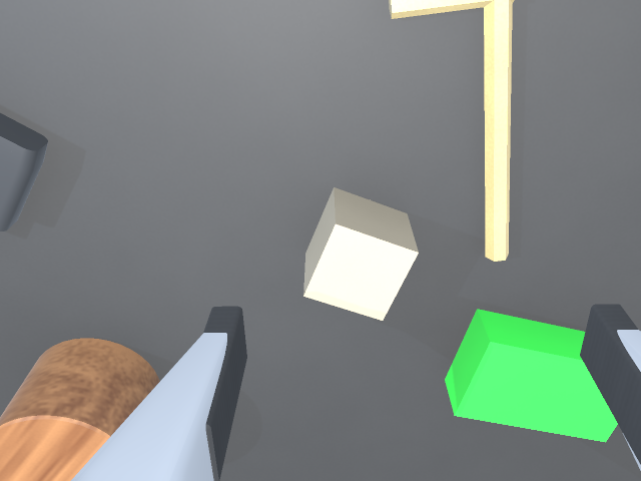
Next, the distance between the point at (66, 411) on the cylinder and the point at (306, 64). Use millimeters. 113
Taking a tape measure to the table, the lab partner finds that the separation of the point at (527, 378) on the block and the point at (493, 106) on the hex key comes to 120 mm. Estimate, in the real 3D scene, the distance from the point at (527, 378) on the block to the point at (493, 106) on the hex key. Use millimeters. 120
